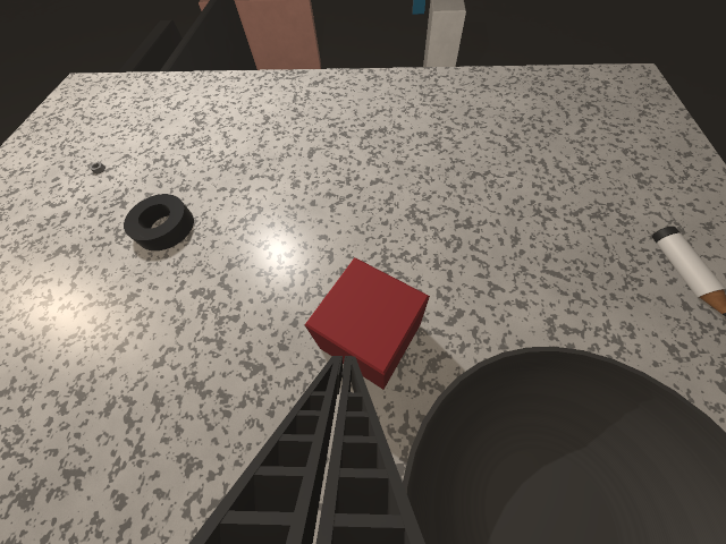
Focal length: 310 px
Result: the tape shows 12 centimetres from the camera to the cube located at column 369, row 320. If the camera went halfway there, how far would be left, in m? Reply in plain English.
That comes to 0.06 meters.
